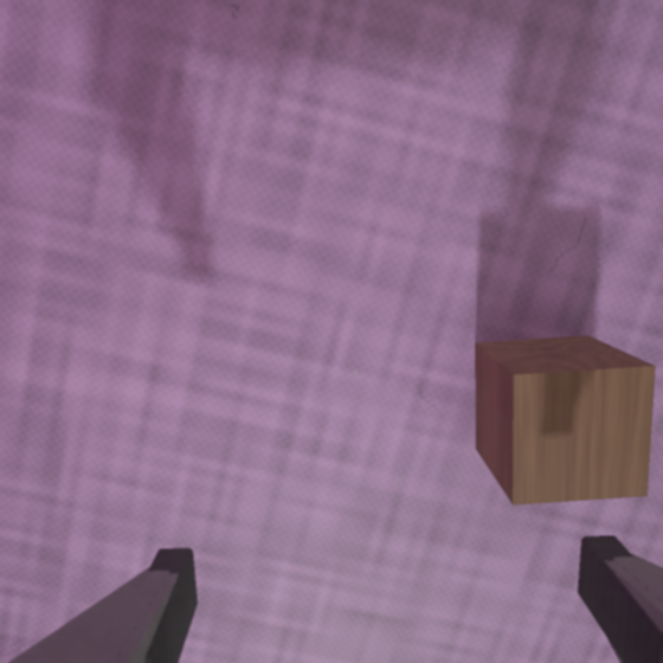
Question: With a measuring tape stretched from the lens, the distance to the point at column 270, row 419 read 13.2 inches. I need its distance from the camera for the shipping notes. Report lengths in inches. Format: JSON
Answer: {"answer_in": 13.2}

